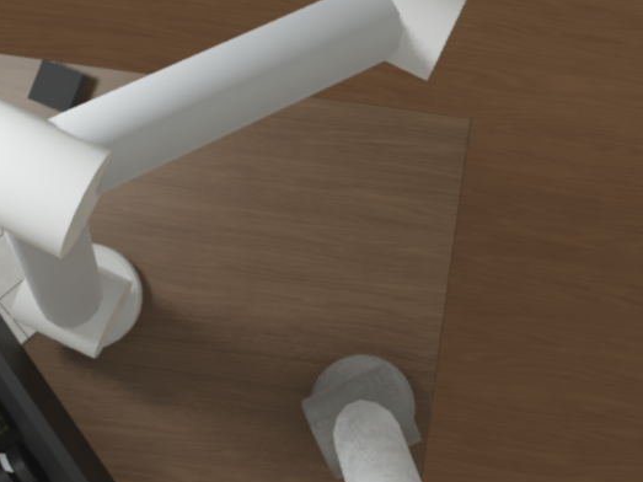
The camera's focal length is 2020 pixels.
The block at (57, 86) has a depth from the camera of 1.96 m.
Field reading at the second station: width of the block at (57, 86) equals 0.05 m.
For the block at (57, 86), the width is 0.05 m.
